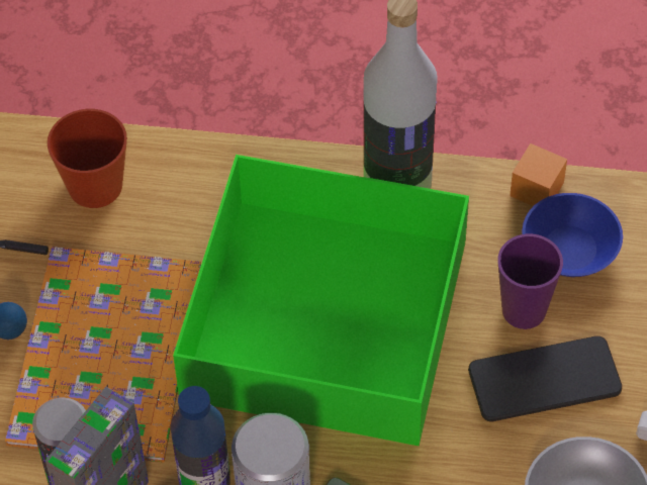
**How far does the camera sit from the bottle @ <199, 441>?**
about 6.4 feet

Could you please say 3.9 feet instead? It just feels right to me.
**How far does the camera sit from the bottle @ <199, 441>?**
about 6.4 feet

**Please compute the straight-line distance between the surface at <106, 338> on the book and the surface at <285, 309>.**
about 0.6 feet

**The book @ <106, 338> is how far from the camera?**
about 7 feet

